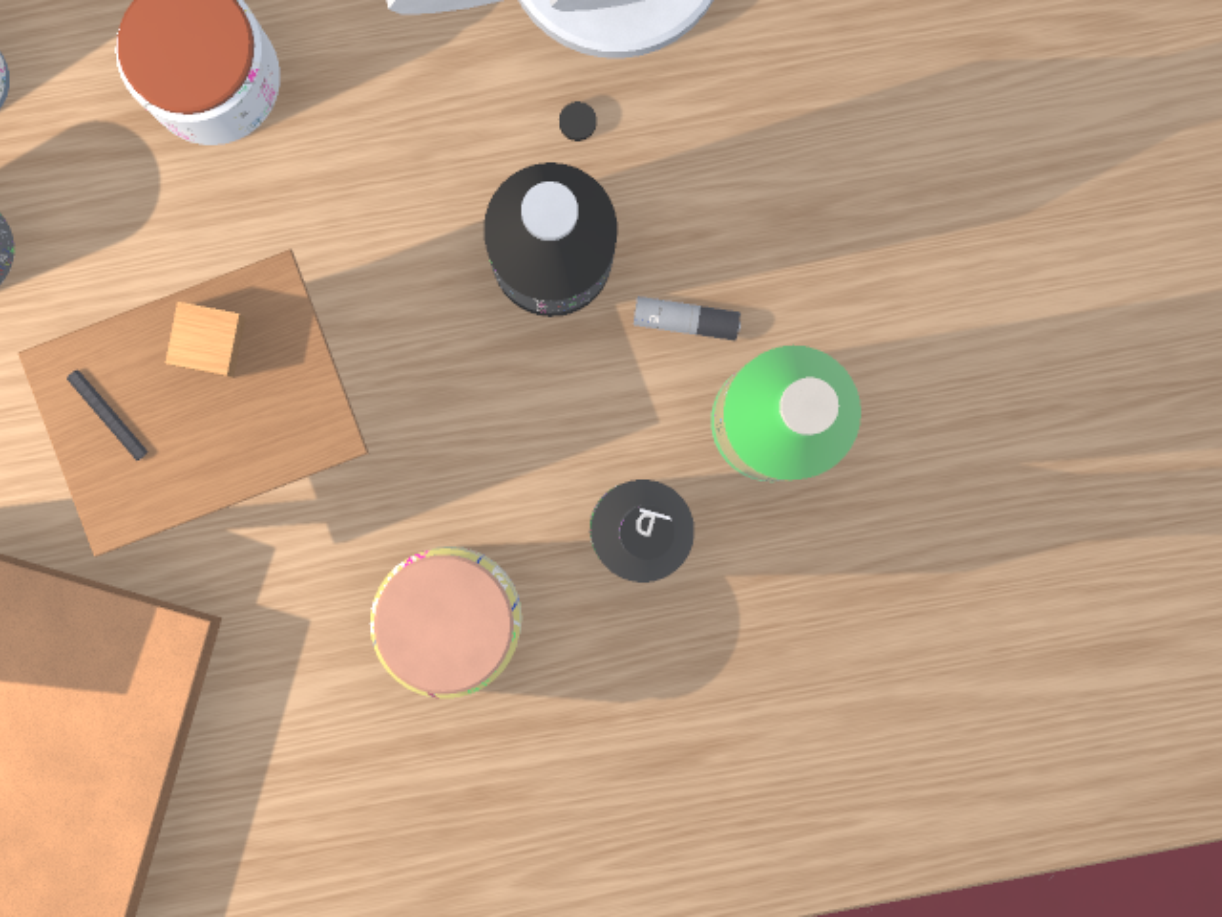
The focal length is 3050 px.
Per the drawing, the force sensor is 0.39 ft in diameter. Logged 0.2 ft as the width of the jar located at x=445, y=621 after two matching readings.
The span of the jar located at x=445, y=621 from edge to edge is 0.2 ft.
